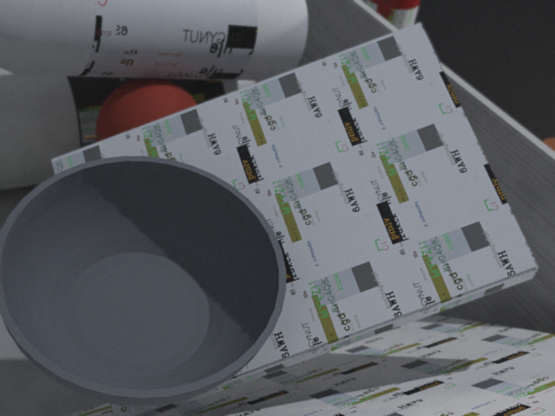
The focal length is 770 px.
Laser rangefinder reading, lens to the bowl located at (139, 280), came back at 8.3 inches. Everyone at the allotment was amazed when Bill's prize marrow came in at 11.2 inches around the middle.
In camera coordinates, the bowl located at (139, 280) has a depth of 8.3 inches.
